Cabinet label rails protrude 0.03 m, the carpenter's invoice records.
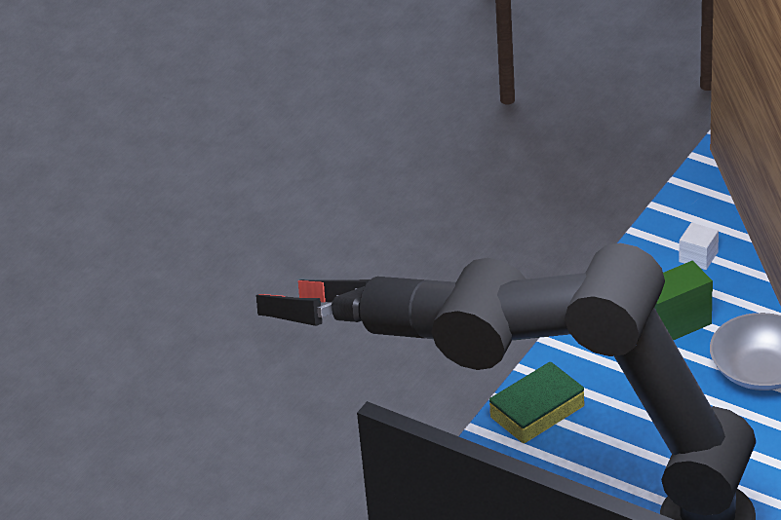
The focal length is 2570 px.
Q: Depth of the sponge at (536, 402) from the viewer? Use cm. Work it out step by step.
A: True span ≈ 10.4 cm
Edge pixels: (500, 425), (573, 379)
Span in pixels = √((573 − 500)² + (425 − 379)²) = 86 px
Depth = focal length × true span / span in pixels = 2570 × 10.4 / 86 = 310.8 cm
